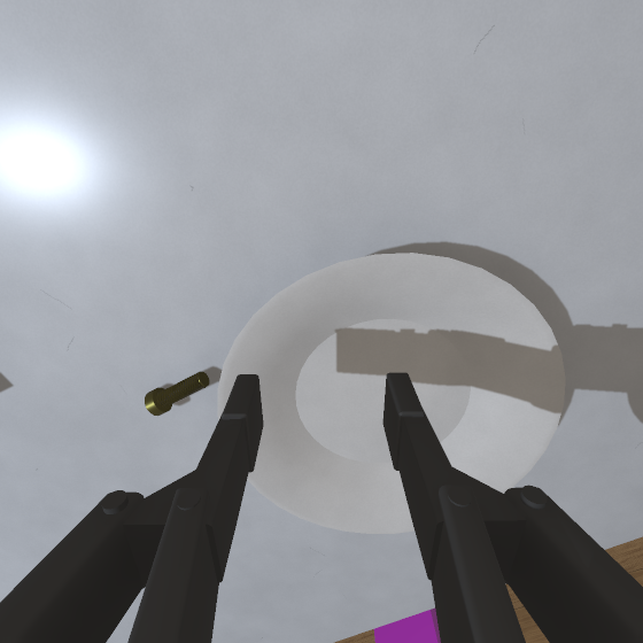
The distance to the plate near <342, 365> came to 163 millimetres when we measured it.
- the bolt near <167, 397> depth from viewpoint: 165 millimetres
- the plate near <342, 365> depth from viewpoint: 163 millimetres
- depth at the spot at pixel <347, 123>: 126 millimetres
